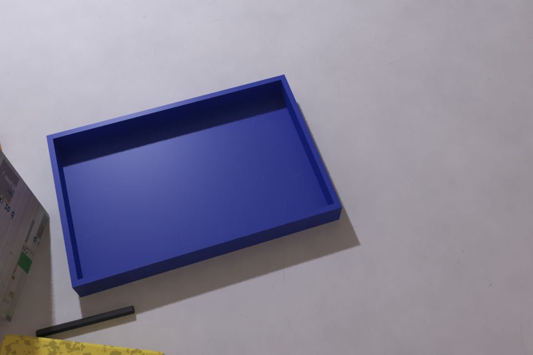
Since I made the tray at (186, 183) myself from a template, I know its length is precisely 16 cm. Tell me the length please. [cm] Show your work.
Physical size = 16.0 cm (your figure)
Answer: 16.0 cm
